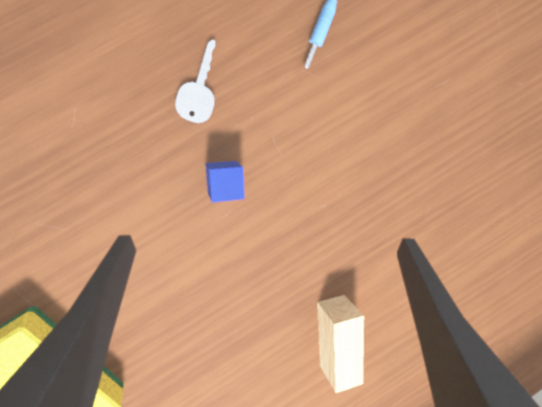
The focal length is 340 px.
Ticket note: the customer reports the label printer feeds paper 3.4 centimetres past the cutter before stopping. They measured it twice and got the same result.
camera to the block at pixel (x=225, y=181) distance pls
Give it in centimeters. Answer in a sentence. The scene depth at the block at pixel (x=225, y=181) is 24.2 centimetres.
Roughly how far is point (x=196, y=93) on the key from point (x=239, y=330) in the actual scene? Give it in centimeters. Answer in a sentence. A straight line from point (x=196, y=93) on the key to point (x=239, y=330) would be 20.6 centimetres long.
